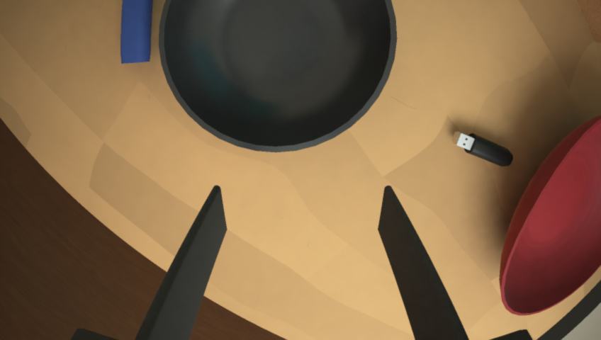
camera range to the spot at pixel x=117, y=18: 13.3 cm
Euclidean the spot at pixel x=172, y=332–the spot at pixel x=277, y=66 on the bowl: 13.1 cm
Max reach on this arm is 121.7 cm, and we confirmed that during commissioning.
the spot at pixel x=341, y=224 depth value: 18.9 cm
